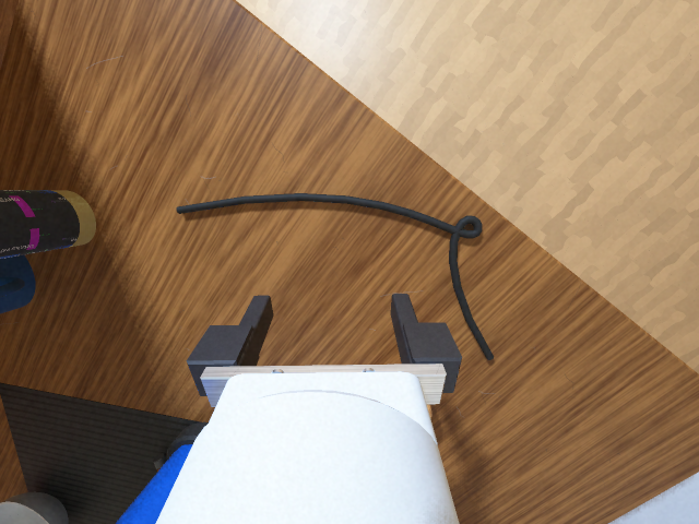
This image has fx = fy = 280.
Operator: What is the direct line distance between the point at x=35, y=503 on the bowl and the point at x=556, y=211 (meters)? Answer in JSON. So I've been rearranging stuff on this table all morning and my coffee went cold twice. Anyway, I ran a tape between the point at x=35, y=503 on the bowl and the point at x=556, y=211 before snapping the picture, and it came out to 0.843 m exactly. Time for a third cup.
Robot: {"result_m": 0.843}
